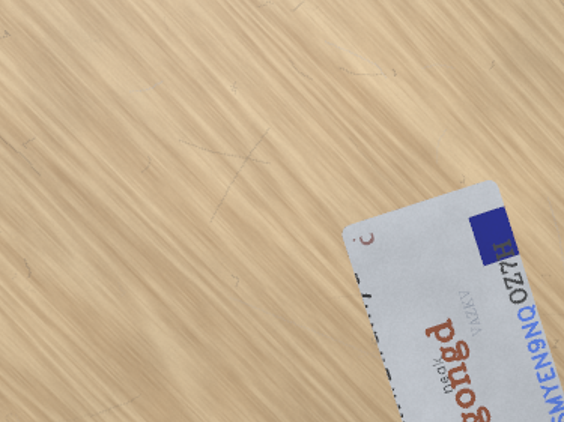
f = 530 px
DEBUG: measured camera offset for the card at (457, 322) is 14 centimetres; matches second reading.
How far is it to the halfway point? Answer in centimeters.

7 cm

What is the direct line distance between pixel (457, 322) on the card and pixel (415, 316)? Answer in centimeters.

Approx. 1.2 cm

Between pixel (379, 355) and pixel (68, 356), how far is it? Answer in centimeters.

Approx. 8.2 cm

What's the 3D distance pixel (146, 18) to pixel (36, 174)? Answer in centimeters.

Approx. 5 cm

